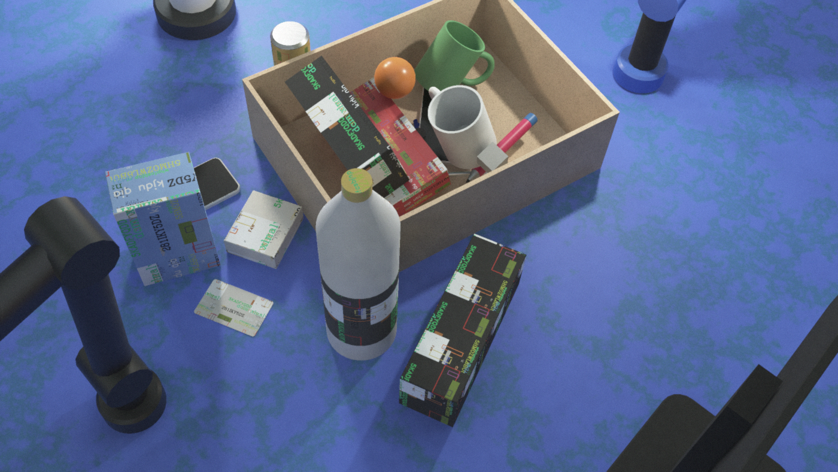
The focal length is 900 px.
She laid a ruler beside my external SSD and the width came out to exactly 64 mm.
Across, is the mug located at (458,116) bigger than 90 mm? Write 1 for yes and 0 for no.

0

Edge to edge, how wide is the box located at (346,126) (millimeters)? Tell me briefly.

The span of the box located at (346,126) from edge to edge is 59 mm.

